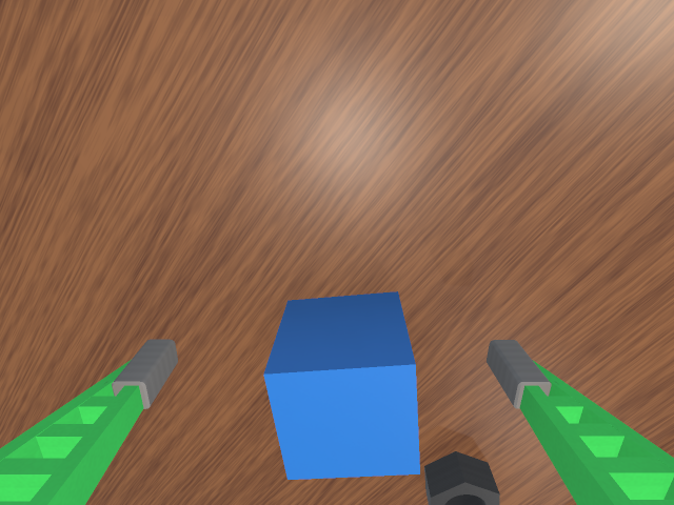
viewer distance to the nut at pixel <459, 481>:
139 mm
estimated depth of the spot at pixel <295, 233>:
119 mm
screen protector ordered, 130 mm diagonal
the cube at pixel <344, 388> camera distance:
94 mm
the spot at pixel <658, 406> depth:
138 mm
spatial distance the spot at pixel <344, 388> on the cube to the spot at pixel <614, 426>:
59 mm
